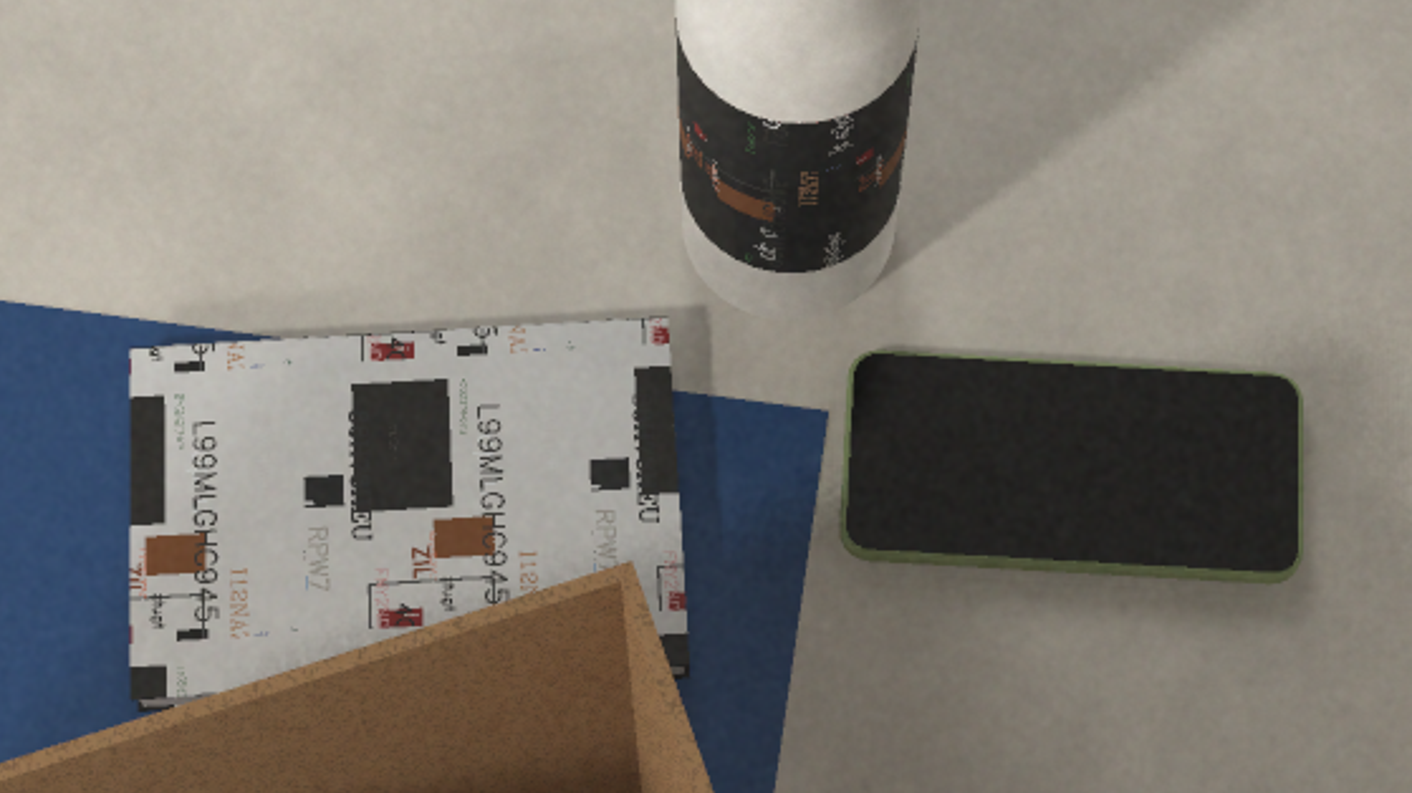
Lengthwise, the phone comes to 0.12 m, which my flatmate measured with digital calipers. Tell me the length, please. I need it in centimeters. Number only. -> 12
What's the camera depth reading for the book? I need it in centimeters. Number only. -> 81.4
